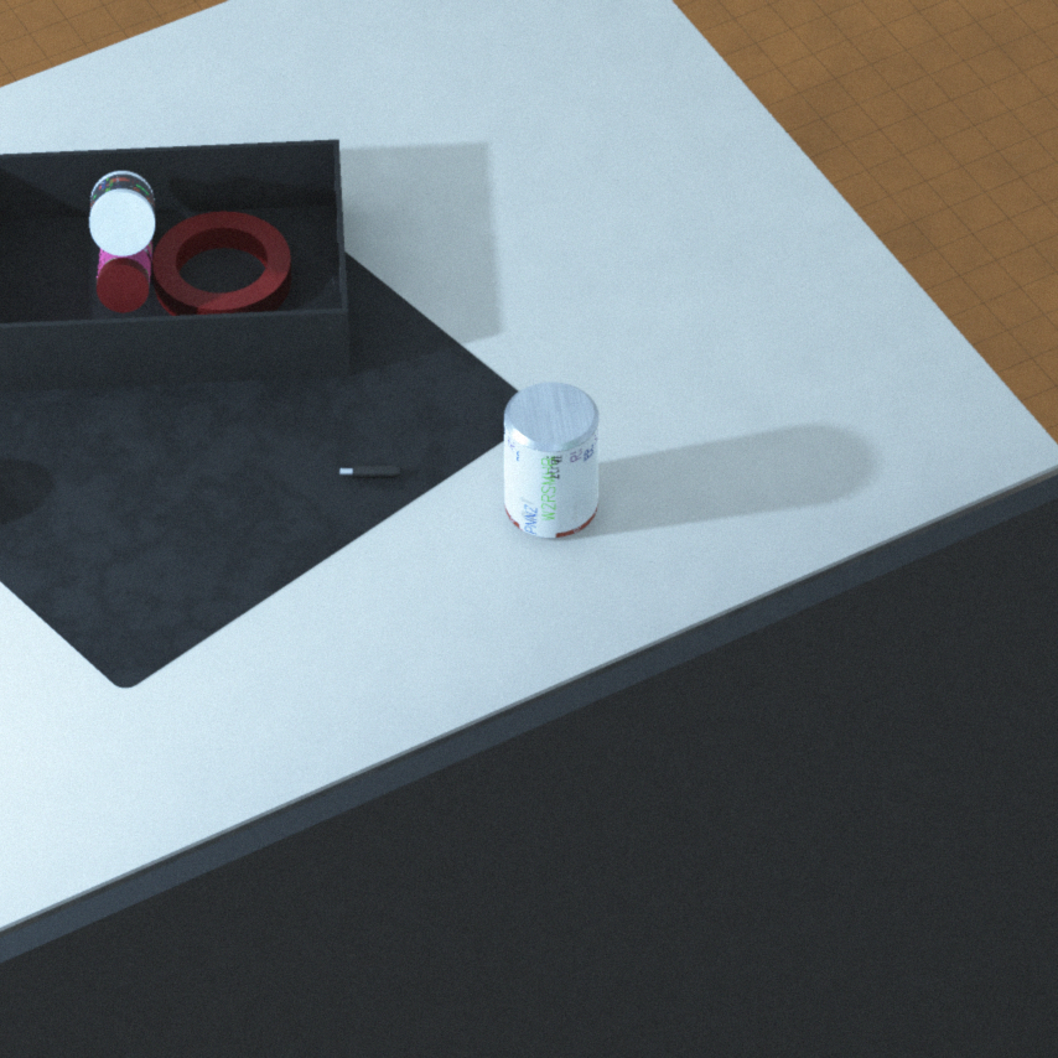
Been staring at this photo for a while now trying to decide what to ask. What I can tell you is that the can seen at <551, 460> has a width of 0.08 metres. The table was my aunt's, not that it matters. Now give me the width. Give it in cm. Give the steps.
True size = 8.0 cm, as given
No estimate is needed, so the answer is 8.0 cm.
